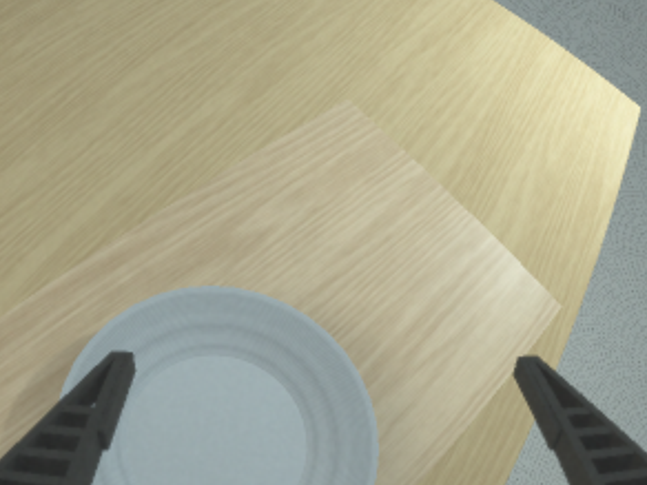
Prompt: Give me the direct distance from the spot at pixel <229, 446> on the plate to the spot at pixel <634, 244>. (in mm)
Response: 1521 mm

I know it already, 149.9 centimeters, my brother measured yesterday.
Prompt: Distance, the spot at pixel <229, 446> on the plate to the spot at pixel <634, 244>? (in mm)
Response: 1499 mm

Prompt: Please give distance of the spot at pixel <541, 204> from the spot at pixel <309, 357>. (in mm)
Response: 280 mm

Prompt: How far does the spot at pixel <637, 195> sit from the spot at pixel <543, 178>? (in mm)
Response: 1310 mm

